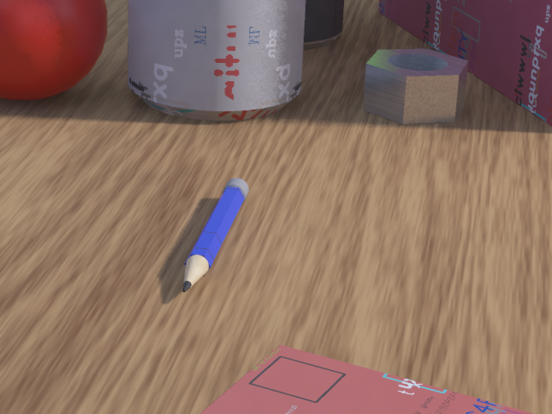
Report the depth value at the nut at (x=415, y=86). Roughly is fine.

24 inches

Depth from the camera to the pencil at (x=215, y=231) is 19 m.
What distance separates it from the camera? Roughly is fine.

Roughly 19 inches. The 19 m figure must have the wrong number or unit.

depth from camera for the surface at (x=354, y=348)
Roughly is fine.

17 inches

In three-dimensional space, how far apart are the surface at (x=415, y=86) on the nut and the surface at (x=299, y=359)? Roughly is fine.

11 inches

